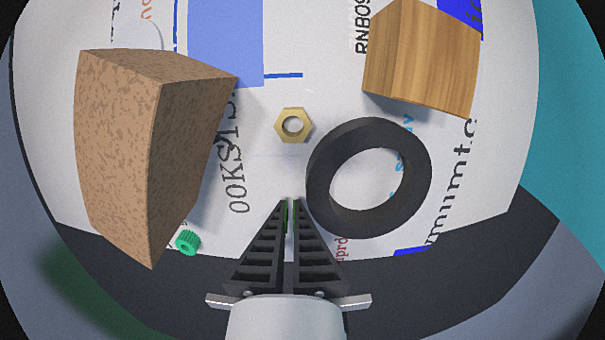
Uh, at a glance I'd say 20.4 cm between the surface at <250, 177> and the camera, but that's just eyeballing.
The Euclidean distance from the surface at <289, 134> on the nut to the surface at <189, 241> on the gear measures 17.5 cm.
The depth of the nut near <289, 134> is 15.4 cm.
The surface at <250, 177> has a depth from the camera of 18 cm.
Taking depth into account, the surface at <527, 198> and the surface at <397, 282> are 145.7 cm apart.
